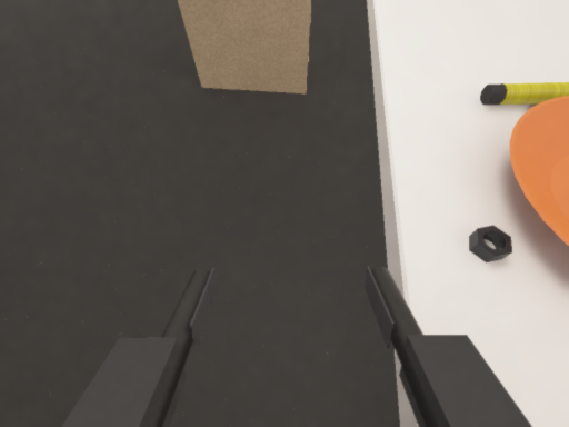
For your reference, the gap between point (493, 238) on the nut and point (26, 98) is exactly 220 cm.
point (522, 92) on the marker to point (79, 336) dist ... 121.2 cm
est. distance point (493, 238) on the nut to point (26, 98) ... 220 cm
